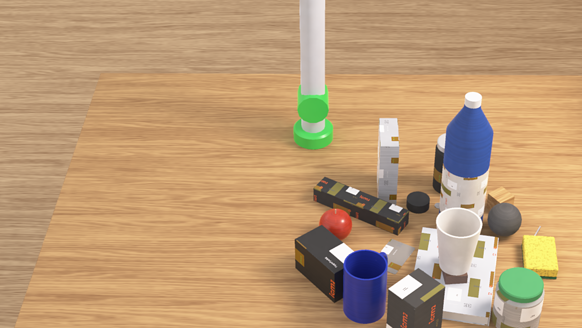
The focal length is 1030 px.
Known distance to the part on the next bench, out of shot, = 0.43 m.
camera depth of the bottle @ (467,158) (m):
1.92
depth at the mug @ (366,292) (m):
1.82
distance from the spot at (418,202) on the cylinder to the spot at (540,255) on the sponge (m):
0.28
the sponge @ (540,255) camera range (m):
1.96
